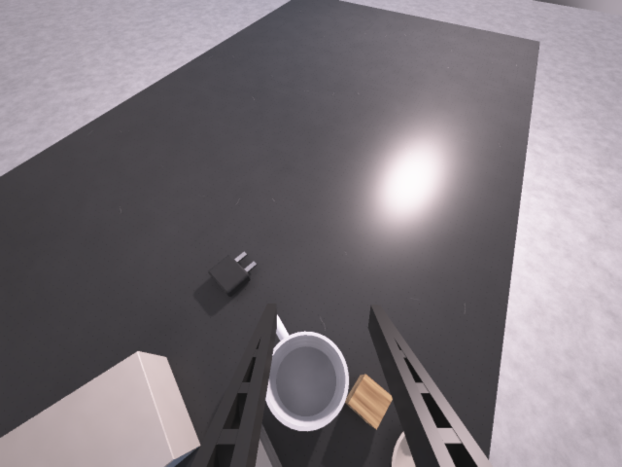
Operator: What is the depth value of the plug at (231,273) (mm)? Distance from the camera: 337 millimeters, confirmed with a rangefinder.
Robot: 337 mm
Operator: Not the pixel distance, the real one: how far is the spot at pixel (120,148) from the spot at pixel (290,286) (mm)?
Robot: 449 mm
